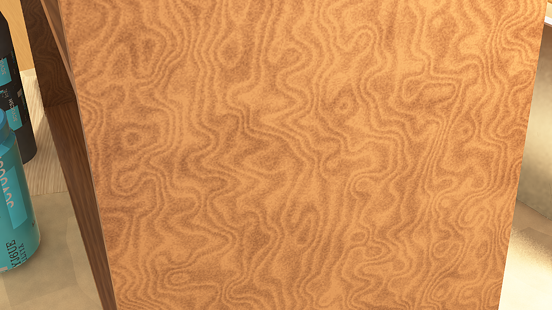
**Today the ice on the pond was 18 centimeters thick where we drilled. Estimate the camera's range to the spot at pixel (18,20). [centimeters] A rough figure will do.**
Looks like 203 centimeters.

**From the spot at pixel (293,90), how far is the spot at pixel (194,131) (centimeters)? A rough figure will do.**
Somewhere around 5 centimeters.

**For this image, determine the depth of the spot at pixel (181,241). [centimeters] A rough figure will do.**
41 centimeters.

